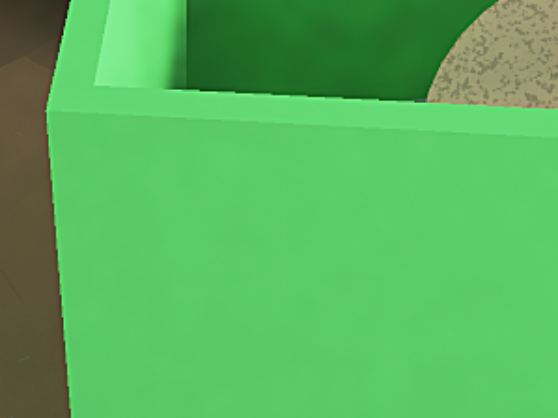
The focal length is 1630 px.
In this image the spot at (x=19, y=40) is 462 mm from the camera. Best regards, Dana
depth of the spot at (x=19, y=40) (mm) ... 462
